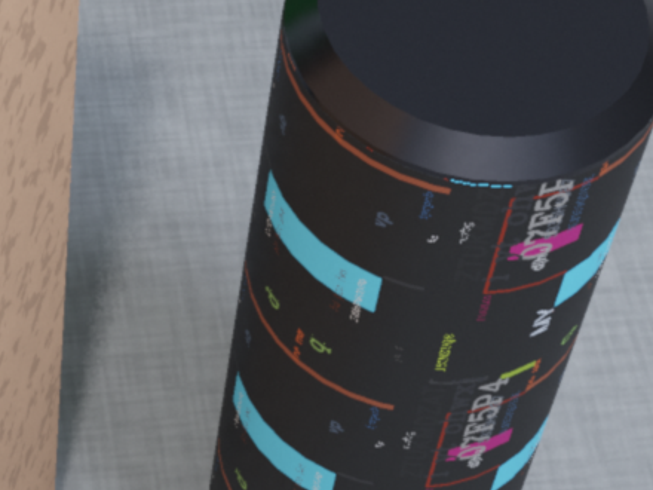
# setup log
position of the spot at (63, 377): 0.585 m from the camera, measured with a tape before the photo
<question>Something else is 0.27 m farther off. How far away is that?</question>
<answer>That would be 0.855 m.</answer>
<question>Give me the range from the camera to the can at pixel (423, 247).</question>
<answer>0.424 m from the camera.</answer>
